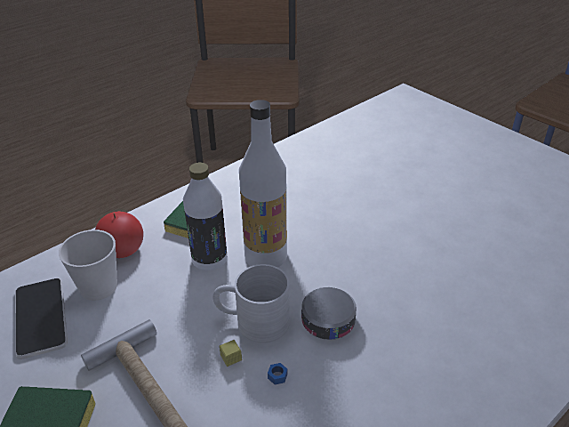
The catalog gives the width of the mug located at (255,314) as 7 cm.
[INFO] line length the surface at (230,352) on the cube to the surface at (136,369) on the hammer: 10 cm
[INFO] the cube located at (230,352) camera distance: 63 cm
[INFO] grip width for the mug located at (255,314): 7 cm
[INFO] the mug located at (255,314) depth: 63 cm
